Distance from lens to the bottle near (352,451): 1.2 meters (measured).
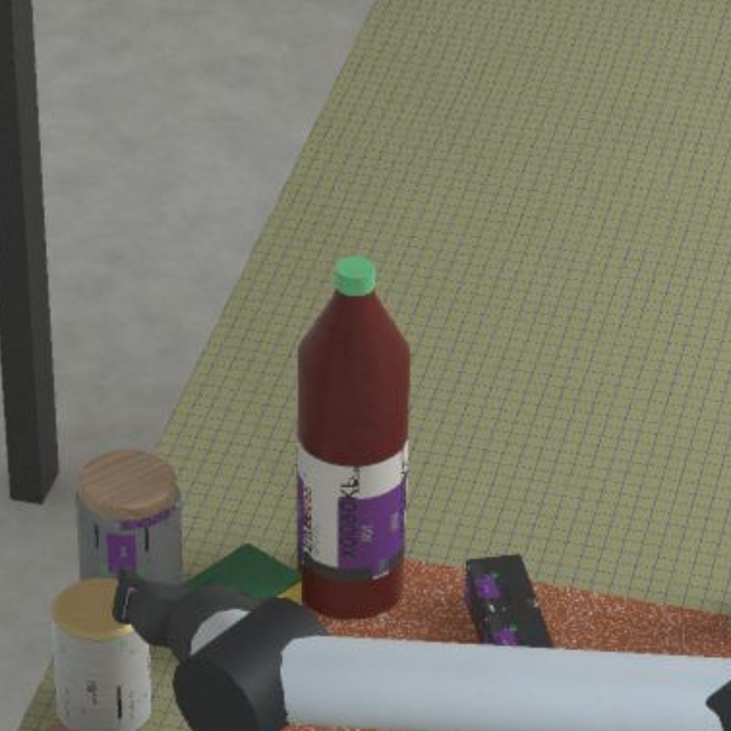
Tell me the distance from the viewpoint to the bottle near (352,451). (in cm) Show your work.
Depth = 120.0 cm (as stated)
No estimate is needed, so the answer is 120.0 cm.
